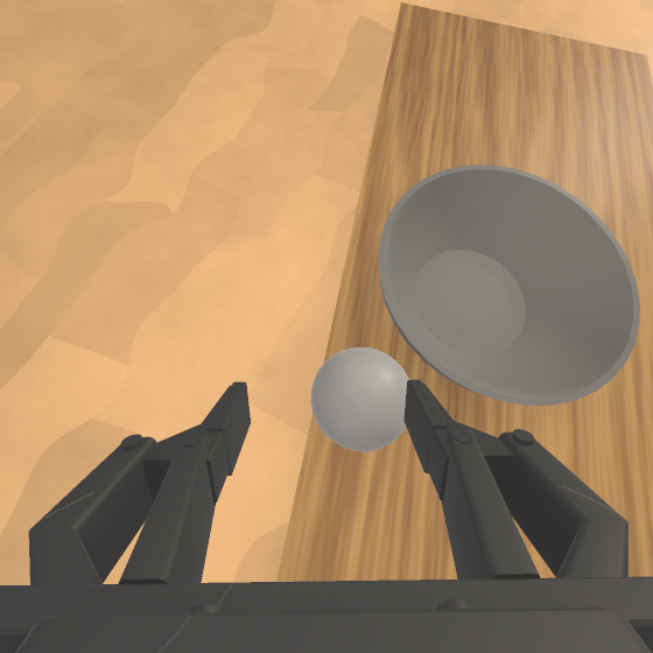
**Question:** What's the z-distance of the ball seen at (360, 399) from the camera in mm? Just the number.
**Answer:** 114

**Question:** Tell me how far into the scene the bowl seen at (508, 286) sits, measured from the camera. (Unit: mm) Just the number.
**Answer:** 180

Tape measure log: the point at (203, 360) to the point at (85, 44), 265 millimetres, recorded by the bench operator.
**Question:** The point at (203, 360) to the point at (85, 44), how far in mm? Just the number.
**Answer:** 265

